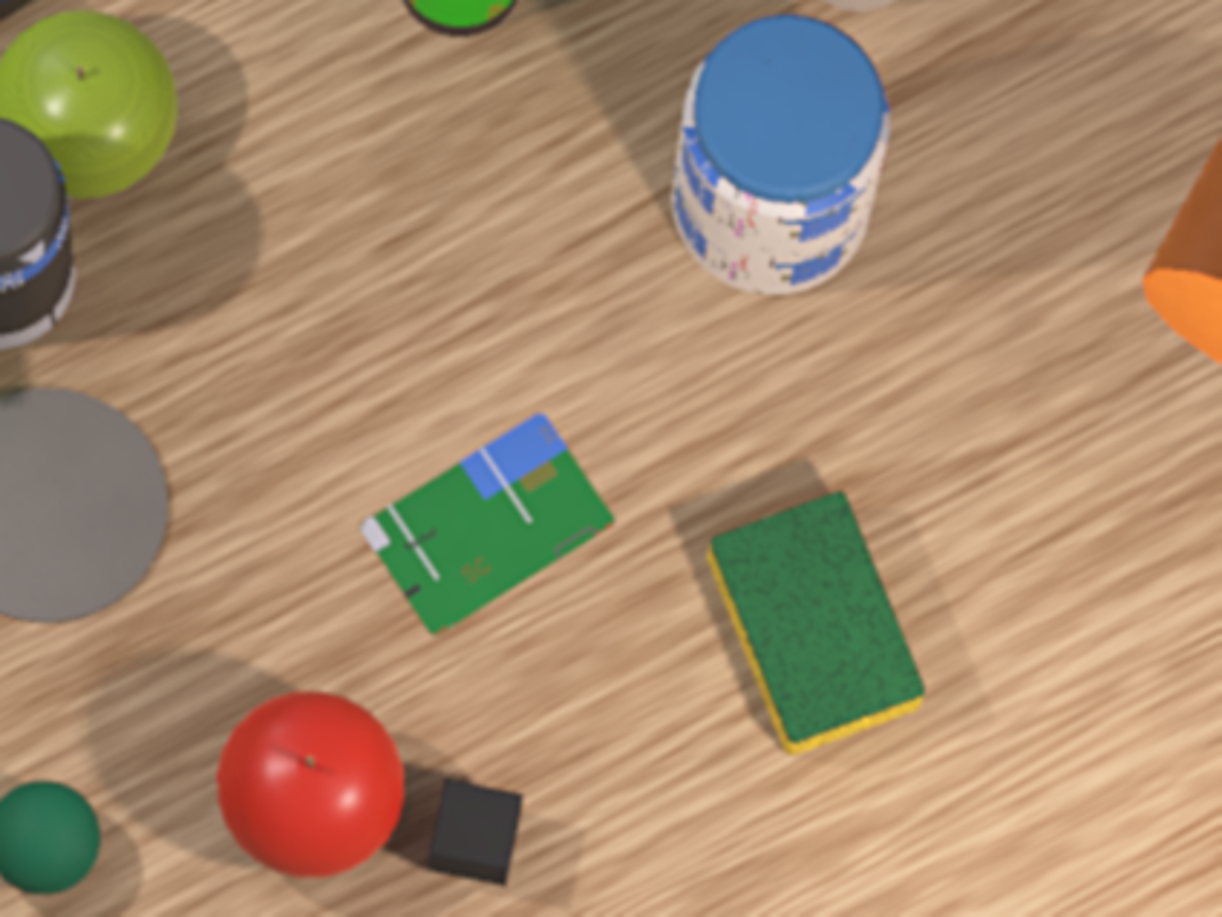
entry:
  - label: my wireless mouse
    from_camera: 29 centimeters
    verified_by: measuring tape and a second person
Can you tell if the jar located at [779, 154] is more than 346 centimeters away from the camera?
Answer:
no
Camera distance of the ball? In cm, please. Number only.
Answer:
294
